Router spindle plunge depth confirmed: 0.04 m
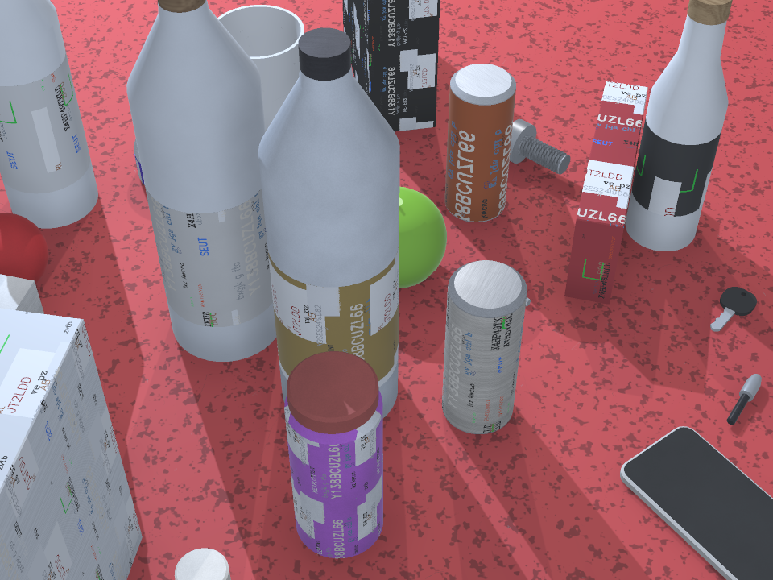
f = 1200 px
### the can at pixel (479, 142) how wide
Maybe 0.051 m.

